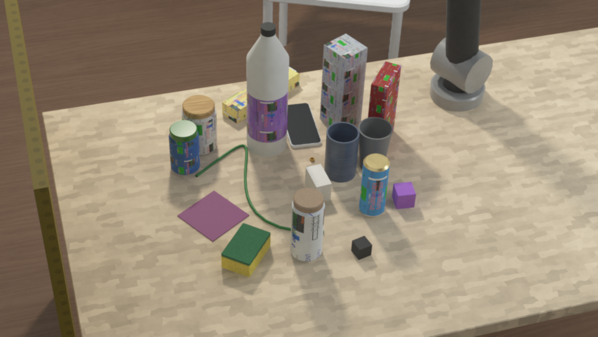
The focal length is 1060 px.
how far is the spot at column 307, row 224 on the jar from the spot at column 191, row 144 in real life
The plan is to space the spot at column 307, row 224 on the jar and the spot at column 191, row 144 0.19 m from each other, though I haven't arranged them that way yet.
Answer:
around 0.34 m
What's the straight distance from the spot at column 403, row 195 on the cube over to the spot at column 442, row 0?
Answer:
around 1.86 m
